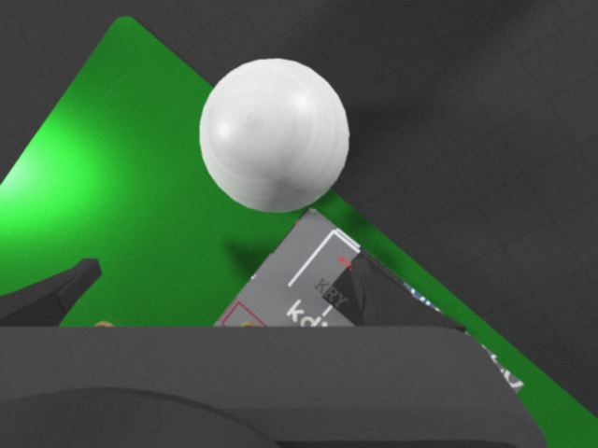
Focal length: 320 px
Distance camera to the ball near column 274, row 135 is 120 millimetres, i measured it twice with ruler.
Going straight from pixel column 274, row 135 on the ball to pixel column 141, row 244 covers 134 millimetres.
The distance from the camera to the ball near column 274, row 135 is 120 millimetres.
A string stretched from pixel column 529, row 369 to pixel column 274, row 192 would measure 159 millimetres.
